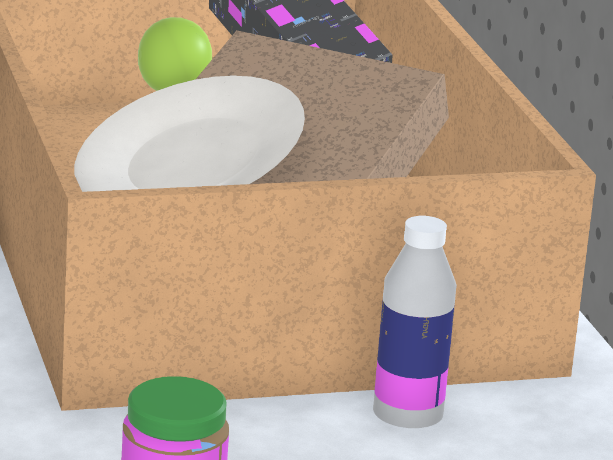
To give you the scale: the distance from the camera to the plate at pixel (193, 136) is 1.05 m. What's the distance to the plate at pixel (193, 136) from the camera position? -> 1.05 m
